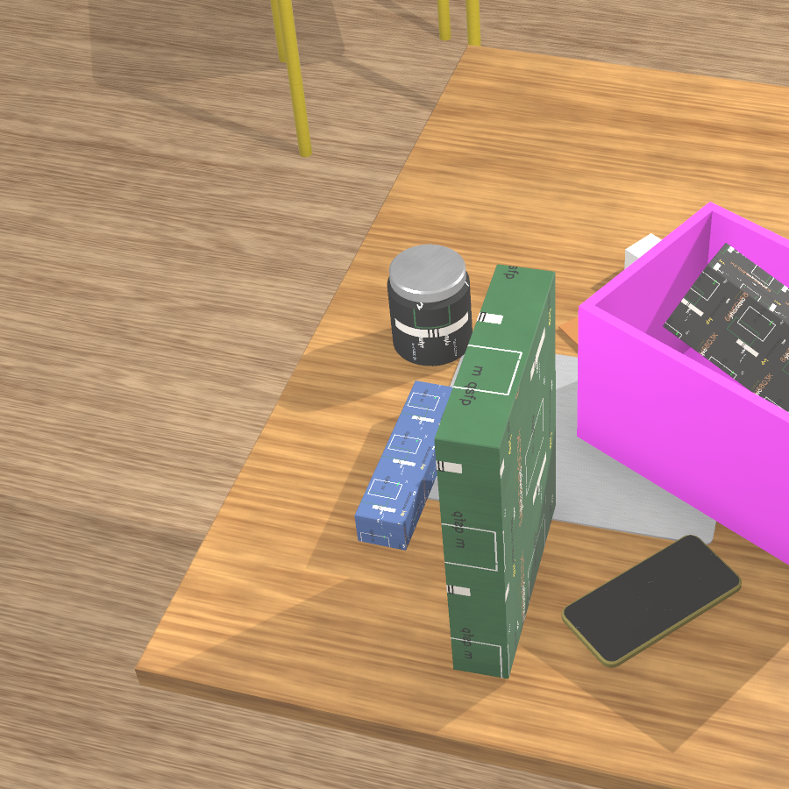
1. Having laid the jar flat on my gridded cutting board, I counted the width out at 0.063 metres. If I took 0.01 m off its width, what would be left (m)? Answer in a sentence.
Going by the figure you gave, it's 0.053 m.
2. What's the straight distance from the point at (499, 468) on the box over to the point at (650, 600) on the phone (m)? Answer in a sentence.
I get 0.231 m.
